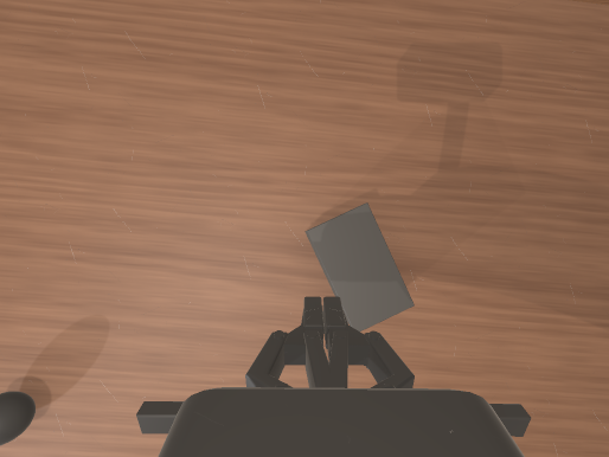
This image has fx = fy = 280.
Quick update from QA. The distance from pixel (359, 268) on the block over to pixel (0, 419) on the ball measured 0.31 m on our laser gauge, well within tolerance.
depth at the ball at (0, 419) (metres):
0.217
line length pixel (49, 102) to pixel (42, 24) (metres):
0.07
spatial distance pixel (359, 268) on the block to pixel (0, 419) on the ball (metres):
0.31
